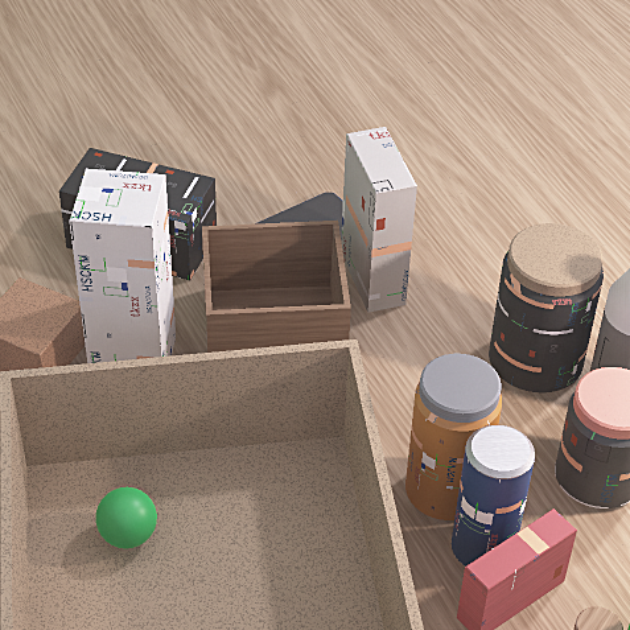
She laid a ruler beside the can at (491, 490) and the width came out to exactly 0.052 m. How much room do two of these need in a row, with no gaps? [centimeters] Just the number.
10.4

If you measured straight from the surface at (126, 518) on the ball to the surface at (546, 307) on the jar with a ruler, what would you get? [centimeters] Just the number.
40.2

